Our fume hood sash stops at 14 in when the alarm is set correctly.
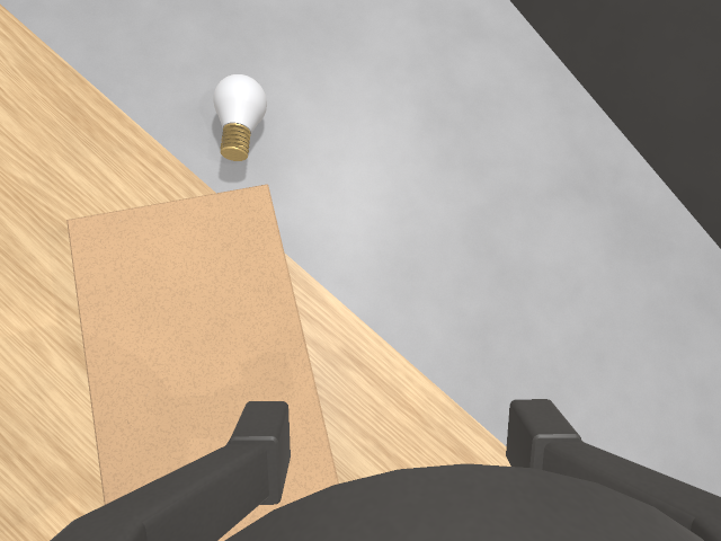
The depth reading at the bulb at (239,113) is 11 in.
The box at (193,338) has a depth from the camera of 8 in.
